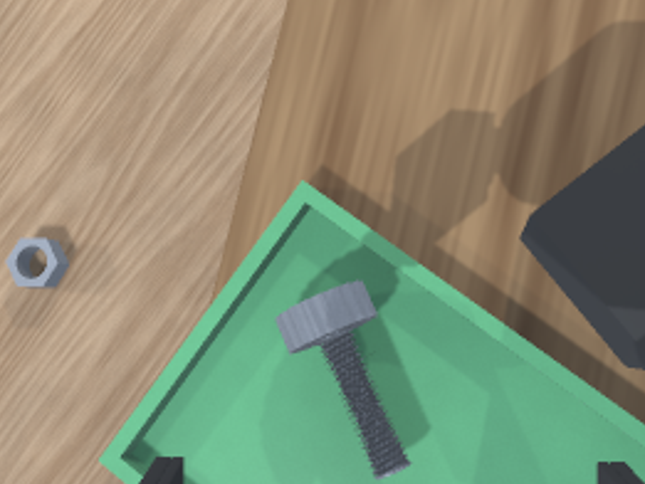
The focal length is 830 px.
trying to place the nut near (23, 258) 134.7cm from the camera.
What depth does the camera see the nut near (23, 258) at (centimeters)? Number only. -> 28.3
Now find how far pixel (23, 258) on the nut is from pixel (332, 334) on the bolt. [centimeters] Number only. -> 11.3
